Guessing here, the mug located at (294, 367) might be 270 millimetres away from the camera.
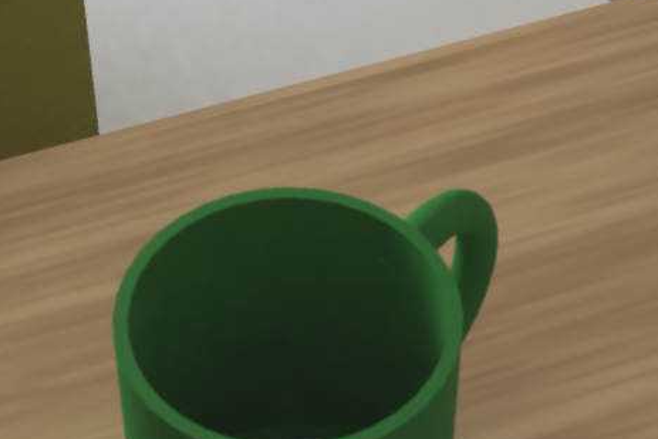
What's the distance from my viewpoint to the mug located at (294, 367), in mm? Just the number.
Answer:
498
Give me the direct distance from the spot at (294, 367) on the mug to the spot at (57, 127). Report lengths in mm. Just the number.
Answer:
201
